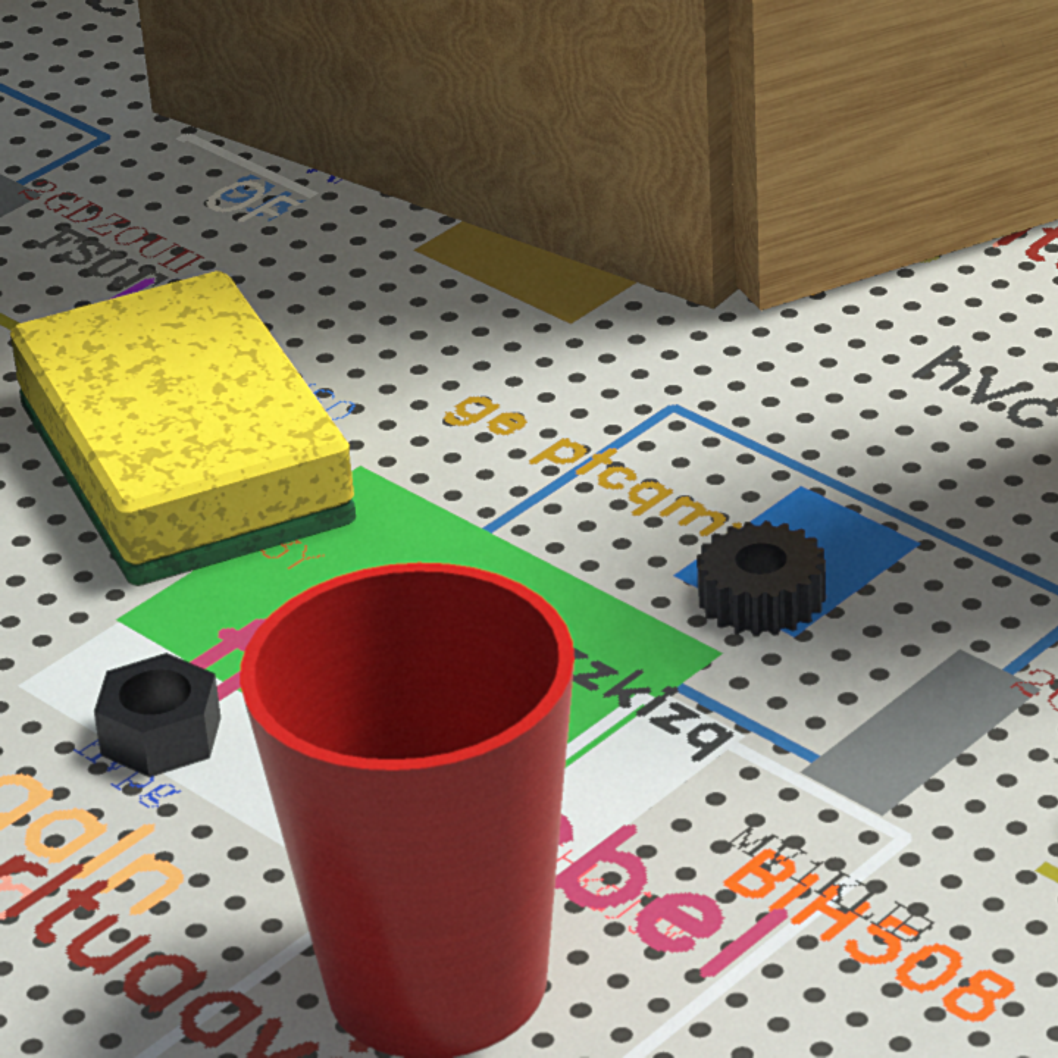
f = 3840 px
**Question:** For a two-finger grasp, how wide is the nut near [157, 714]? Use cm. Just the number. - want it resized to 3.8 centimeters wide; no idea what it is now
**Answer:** 2.8

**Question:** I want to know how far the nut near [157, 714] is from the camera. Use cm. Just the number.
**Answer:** 87.8

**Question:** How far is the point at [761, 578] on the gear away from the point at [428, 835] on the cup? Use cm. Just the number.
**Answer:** 17.9

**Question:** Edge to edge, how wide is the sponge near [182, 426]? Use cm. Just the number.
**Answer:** 6.7

